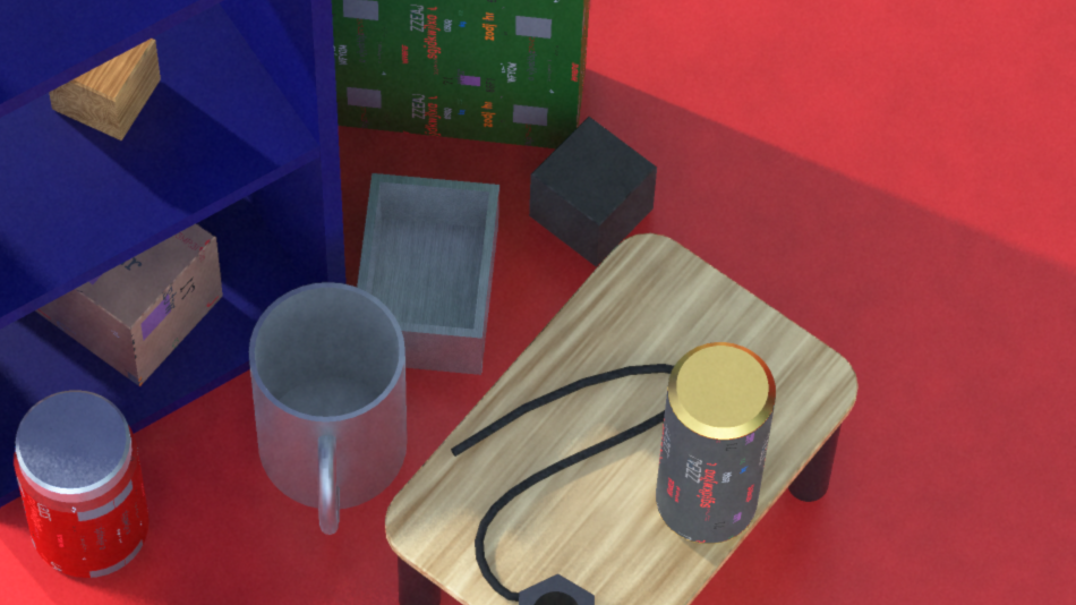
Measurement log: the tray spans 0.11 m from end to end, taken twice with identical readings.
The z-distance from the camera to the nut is 2 m.
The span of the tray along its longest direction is 0.11 m.
